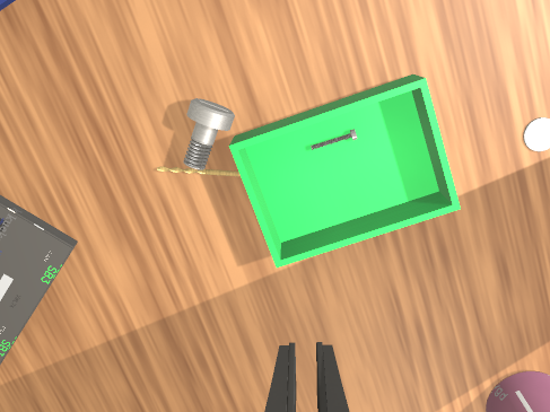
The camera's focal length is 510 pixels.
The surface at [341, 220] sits 37.8 centimetres from the camera.
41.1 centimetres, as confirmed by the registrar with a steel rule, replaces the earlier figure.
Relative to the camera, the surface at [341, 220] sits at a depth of 41.1 centimetres.
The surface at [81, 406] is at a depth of 47.8 centimetres.
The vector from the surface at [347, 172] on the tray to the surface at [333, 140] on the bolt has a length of 2.9 centimetres.
